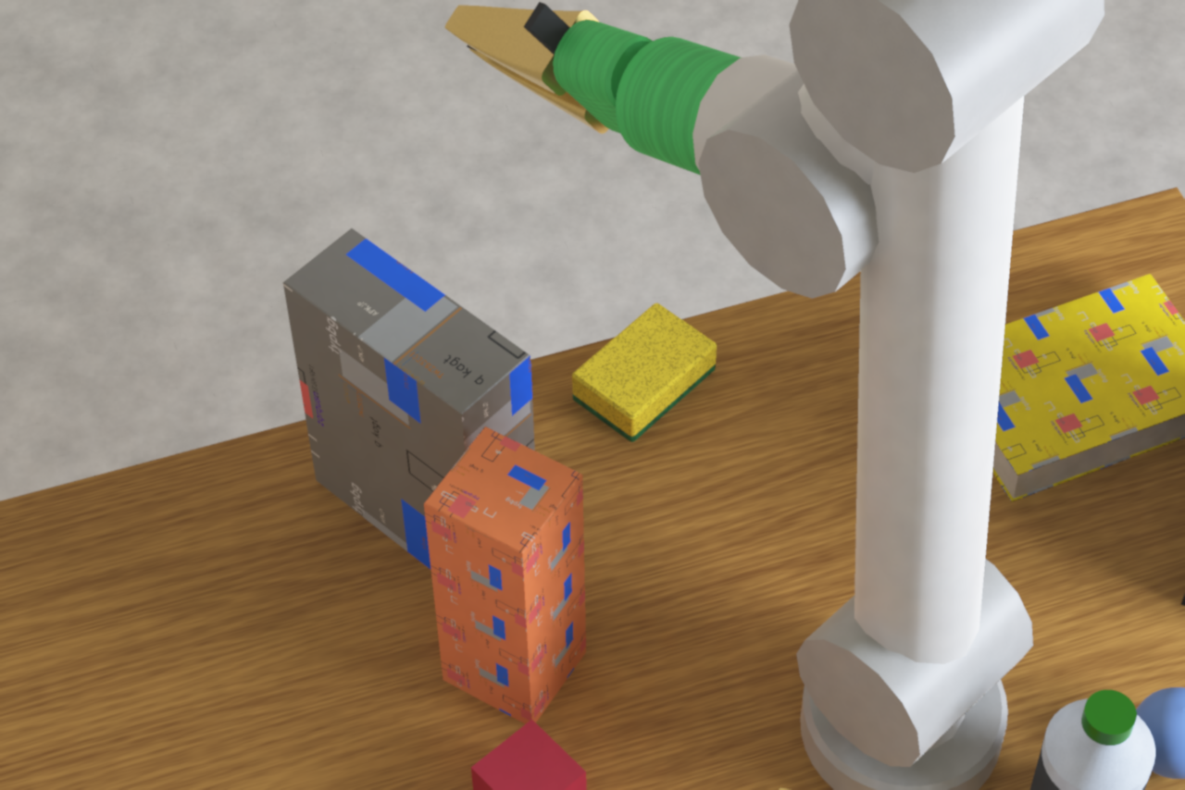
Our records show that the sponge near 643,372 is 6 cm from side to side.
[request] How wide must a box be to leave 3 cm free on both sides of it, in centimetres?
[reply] 12 cm
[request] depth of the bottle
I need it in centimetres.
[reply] roughly 137 cm
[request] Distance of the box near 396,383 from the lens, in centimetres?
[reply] roughly 143 cm
